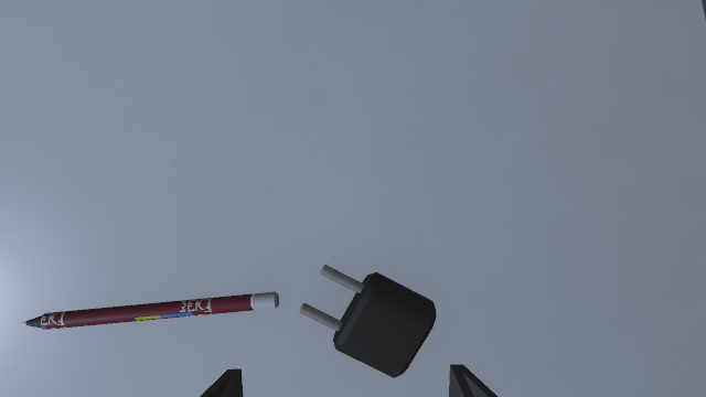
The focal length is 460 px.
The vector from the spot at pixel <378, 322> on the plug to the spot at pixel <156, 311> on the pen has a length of 0.094 meters.
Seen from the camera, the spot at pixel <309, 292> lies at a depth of 0.201 meters.
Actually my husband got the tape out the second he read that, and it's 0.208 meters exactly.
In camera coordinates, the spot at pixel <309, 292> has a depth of 0.208 meters.
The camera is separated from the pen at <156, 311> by 0.202 meters.
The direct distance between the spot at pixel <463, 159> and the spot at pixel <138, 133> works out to 0.138 meters.
